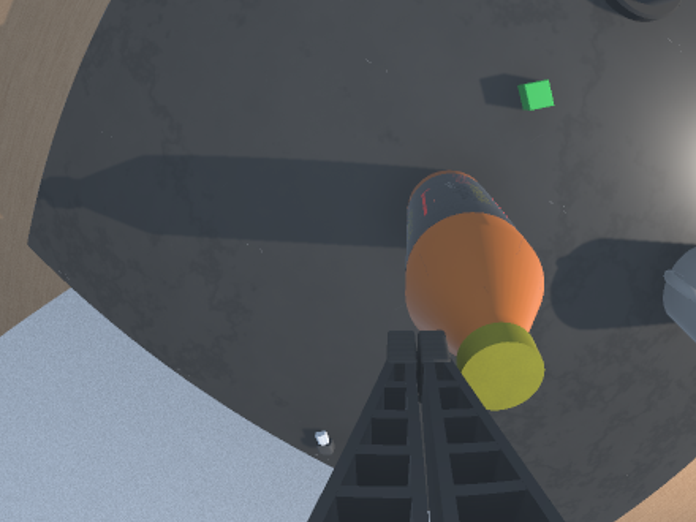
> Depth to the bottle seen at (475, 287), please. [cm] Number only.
16
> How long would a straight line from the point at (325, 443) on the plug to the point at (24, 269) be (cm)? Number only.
167
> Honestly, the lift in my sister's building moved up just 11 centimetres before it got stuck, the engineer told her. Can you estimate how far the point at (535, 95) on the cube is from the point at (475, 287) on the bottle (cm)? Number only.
20
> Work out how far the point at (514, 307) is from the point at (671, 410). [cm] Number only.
44
